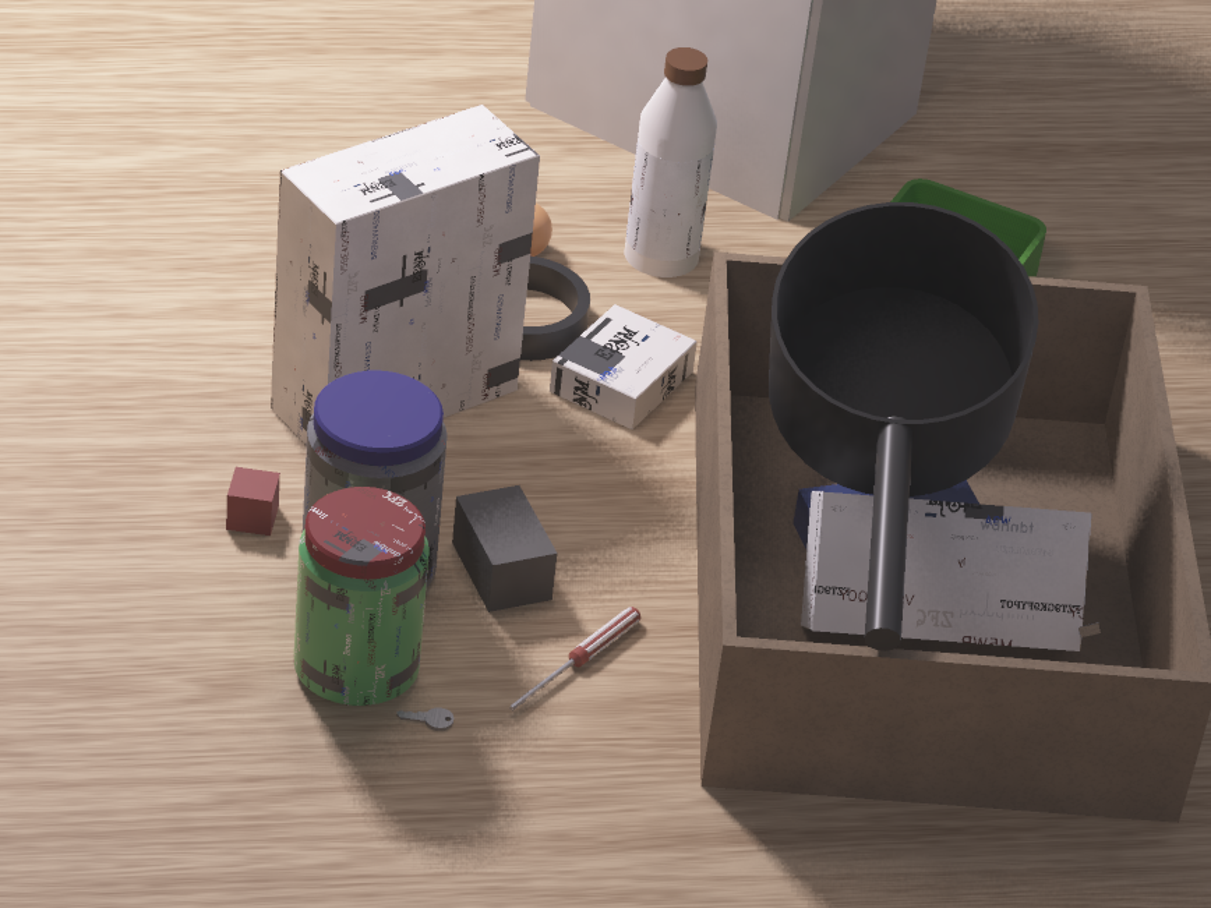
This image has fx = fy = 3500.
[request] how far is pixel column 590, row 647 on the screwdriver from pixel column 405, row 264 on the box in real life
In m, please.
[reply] A straight line from pixel column 405, row 264 on the box to pixel column 590, row 647 on the screwdriver would be 0.3 metres long.
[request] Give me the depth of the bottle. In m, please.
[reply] Relative to the camera, the bottle sits at a depth of 2.5 metres.
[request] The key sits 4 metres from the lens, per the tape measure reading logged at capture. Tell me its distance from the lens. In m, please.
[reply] Along the camera's viewing axis, the key is 4 metres out.
